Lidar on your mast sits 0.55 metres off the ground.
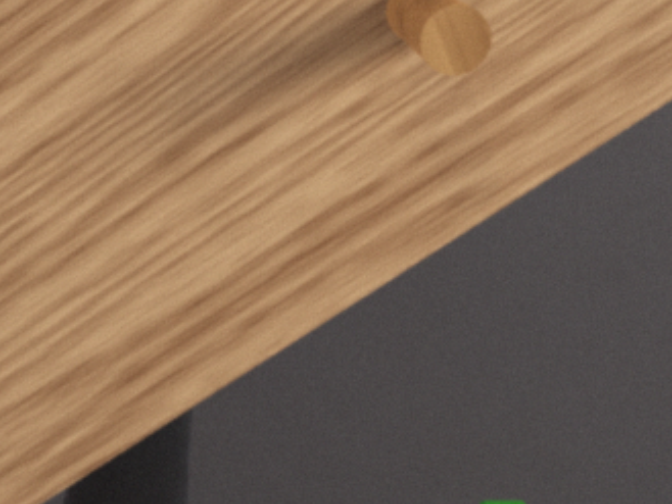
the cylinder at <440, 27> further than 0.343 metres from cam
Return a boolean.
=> False
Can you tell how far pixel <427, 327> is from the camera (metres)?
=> 1.332 metres
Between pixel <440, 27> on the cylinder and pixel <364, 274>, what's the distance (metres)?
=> 0.112 metres
